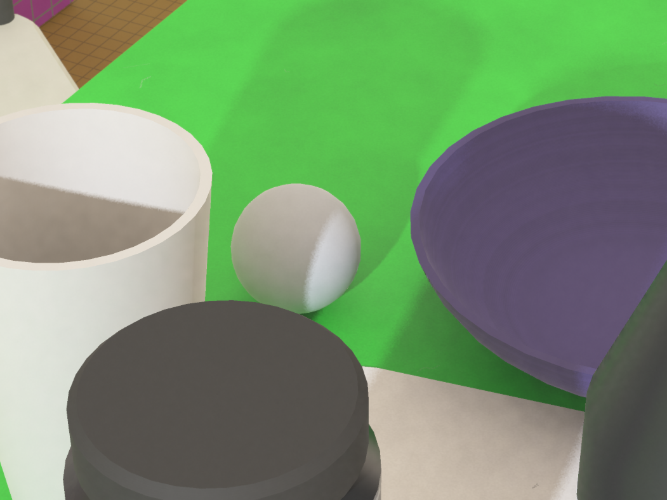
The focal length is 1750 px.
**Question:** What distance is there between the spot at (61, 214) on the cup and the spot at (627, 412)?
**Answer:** 21.8 cm.

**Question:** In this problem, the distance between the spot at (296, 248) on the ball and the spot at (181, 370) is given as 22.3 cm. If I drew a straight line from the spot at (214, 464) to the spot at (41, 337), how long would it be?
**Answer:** 13.4 cm.

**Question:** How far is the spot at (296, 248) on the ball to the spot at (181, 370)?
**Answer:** 22.3 cm.

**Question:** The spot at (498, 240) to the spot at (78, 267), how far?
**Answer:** 20.9 cm.

